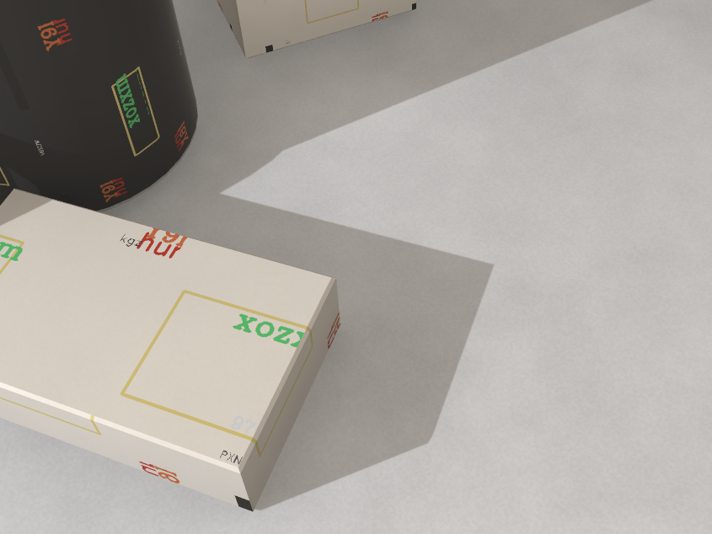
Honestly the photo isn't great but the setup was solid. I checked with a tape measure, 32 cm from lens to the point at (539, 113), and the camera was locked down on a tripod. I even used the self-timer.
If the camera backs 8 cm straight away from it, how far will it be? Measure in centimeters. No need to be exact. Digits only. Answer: 40
